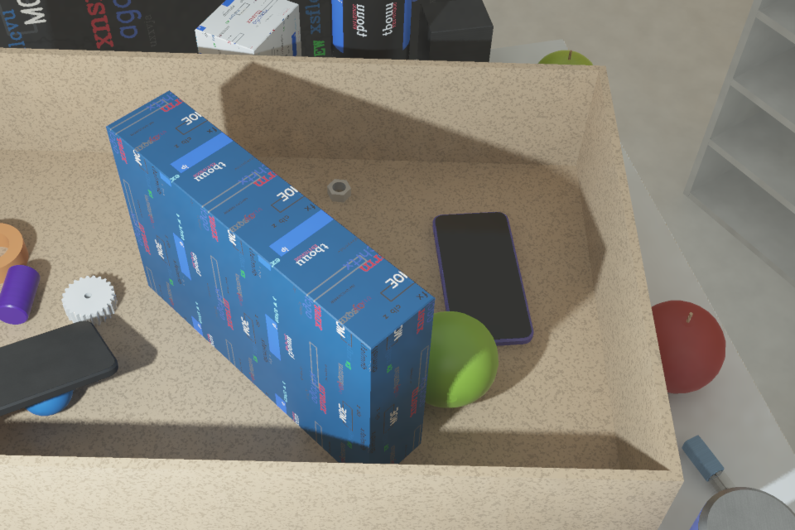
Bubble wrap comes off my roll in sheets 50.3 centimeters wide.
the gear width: 4.4 centimeters
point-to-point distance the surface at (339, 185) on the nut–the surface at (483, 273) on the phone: 16.6 centimeters
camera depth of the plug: 74.9 centimeters
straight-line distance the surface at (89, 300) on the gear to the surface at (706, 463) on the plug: 50.7 centimeters
